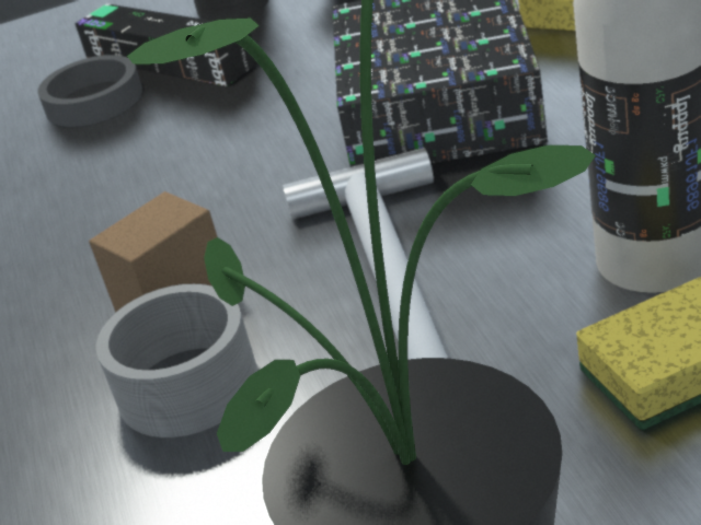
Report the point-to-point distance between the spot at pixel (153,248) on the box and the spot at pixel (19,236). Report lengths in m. 0.22 m
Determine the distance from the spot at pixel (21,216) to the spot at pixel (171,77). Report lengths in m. 0.235 m
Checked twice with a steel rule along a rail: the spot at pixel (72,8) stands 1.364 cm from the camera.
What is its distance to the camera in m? About 1.364 m, going by the photo. Is 1.364 cm a typo?
